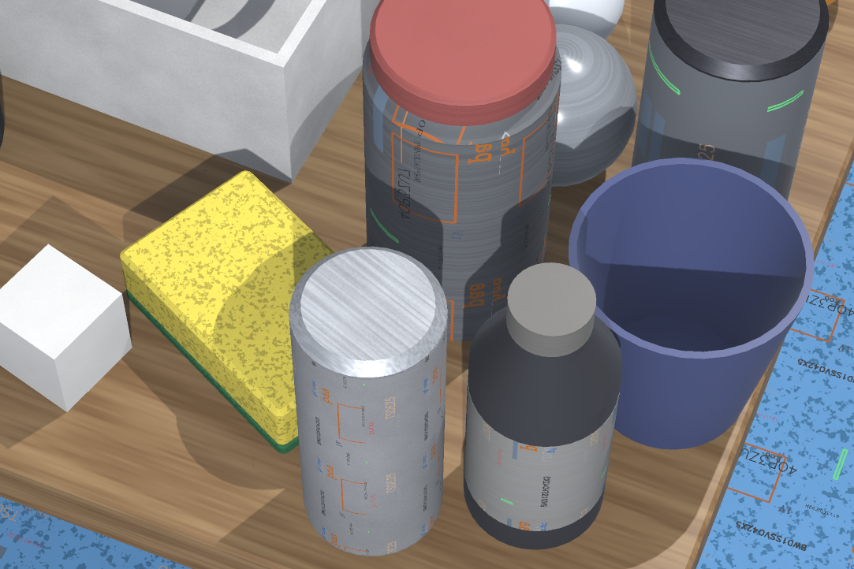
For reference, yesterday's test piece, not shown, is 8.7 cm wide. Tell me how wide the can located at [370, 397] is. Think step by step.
Distance ≈ 77.6 cm
Endpoints: (296, 401), (445, 401)
Apparent span = 445 − 296 = 149 px
Focal length ≈ 2240 px
Actual span = distance × apparent span / focal length = 77.6 × 149 / 2240 = 5.2 cm
